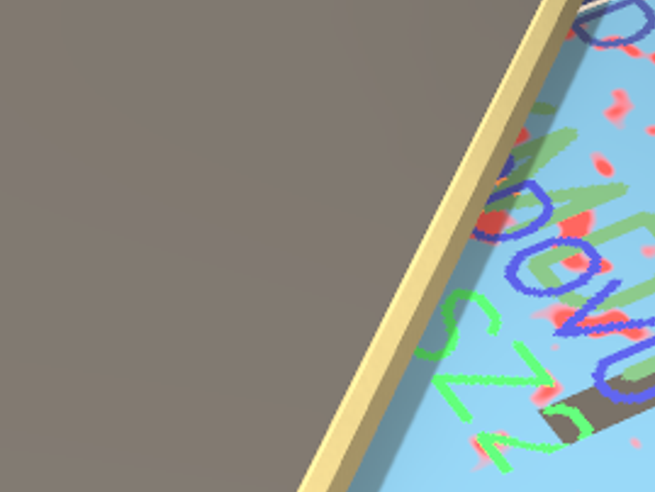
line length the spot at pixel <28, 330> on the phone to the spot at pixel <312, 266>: 3 cm
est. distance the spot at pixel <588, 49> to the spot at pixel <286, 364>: 6 cm
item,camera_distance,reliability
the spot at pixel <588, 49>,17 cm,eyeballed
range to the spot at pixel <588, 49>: 30 cm
